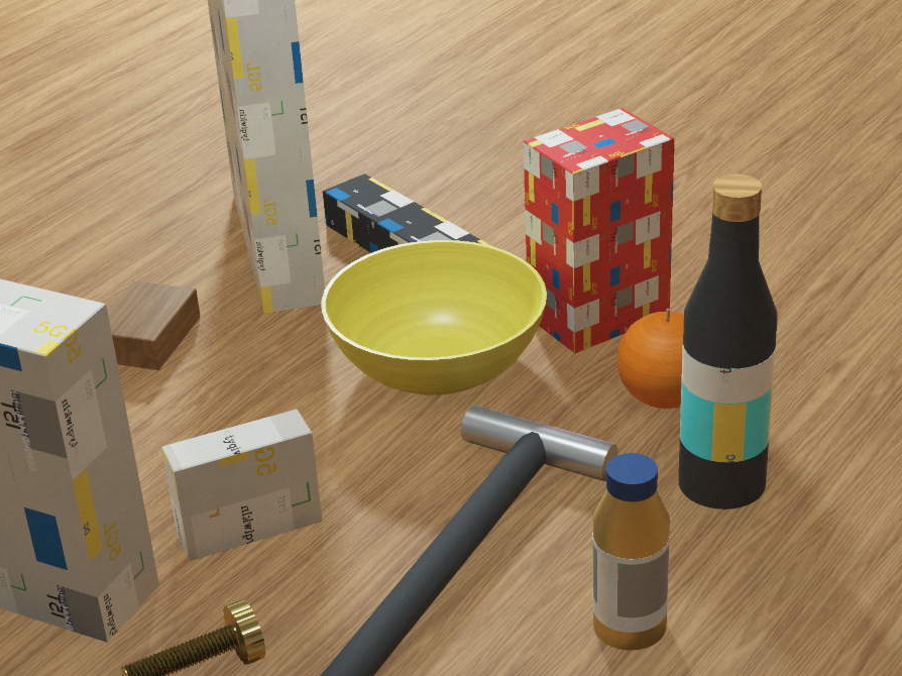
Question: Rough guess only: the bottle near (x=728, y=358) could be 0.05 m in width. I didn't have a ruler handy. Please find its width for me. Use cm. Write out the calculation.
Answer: Depth ~ 112.7 cm
Edges: (683, 339), (775, 344)
Size in the image = sqrt((775 - 683)**2 + (344 - 339)**2) = 92 px
Focal length ~ 1760 px
Real size = depth * size in the image / focal length = 112.7 * 92 / 1760 = 5.9 cm
